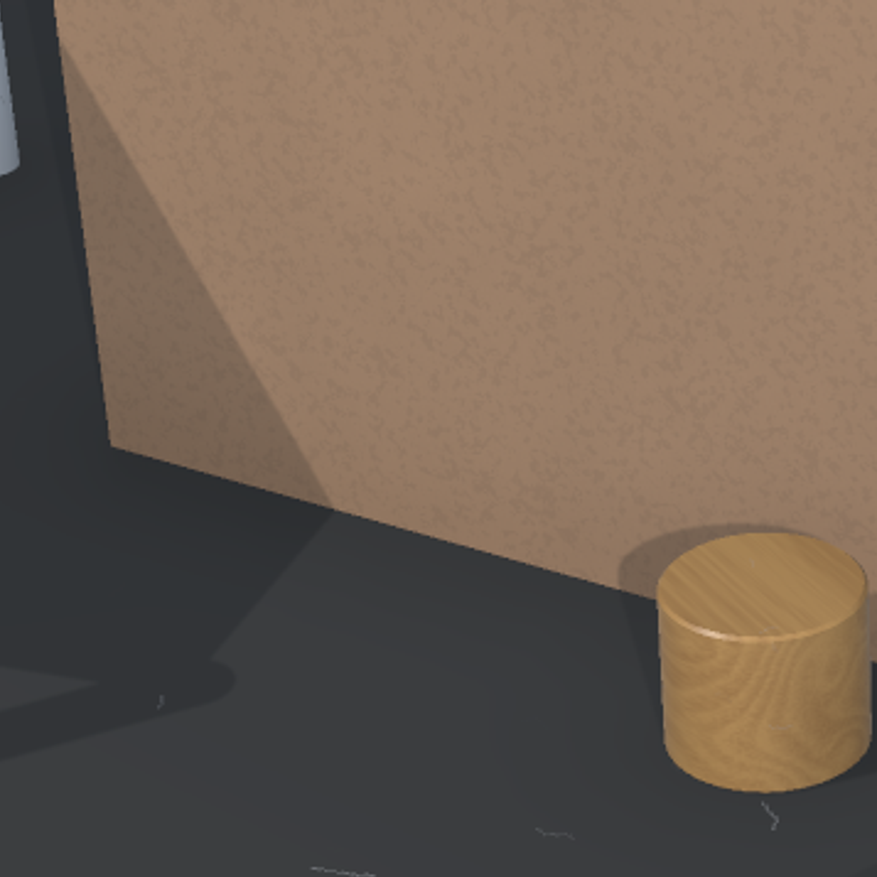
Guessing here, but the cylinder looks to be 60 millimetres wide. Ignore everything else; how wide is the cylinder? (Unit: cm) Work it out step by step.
Depth ≈ 74.1 cm
Endpoints: (661, 665), (867, 660)
Size in pixels = √((867 − 661)² + (665 − 660)²) = 206 px
Focal length ≈ 4150 px
True size = depth × size in pixels / focal length = 74.1 × 206 / 4150 = 3.7 cm
